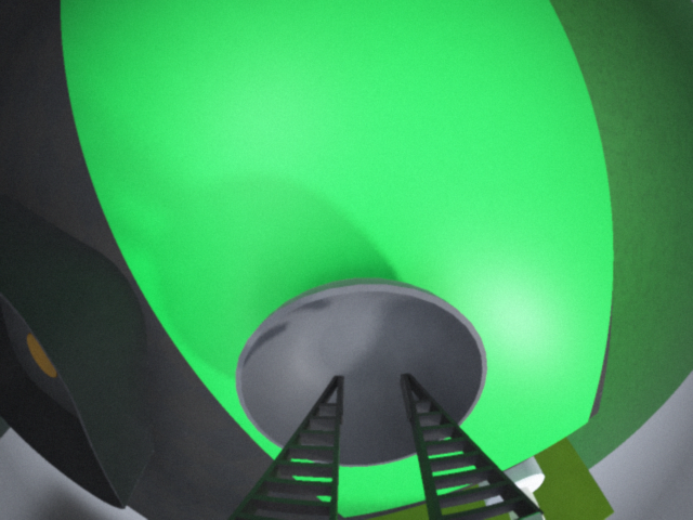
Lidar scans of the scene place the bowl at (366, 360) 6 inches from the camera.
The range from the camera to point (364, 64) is 4 inches.
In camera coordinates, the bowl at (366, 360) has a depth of 6 inches.
